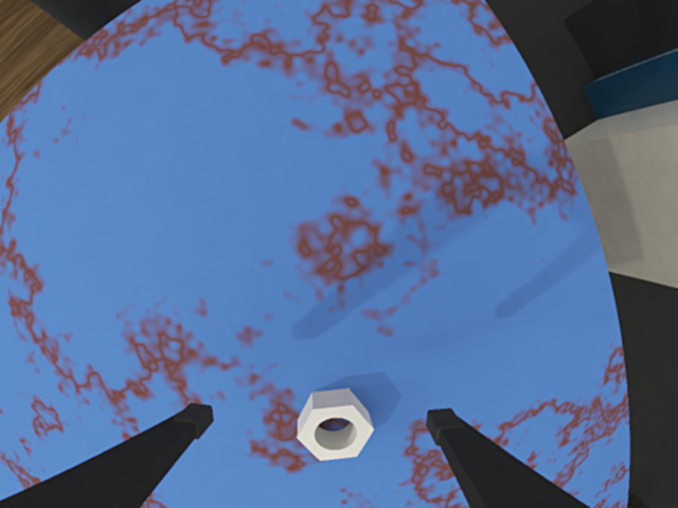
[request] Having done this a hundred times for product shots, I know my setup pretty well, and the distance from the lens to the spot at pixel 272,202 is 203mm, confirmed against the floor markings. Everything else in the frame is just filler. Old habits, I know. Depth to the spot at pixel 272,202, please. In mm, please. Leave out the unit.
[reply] 203
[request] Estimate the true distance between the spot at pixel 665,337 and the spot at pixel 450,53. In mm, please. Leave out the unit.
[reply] 2885
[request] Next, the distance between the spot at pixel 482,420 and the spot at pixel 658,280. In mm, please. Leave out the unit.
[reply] 1536
